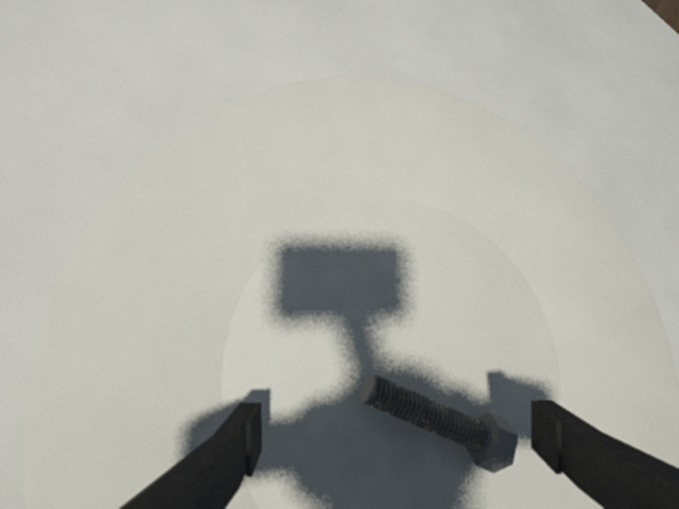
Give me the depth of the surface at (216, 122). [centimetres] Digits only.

16

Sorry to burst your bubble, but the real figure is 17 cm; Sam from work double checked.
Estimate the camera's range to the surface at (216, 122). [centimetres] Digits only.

17

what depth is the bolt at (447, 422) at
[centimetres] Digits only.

16

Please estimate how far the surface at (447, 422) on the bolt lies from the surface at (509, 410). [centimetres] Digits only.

4

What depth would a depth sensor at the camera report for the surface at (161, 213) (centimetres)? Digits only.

16

